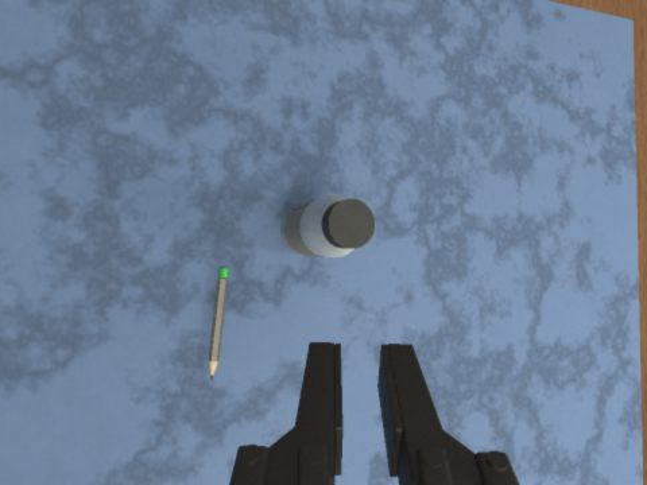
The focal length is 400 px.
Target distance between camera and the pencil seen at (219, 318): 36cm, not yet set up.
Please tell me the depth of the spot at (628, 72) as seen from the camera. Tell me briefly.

Around 46.1cm.

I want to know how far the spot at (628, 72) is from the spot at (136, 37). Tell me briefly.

It's about 52cm.

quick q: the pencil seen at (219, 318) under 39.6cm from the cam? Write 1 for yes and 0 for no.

1

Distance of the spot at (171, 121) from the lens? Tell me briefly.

It's roughly 30.3cm from the lens.

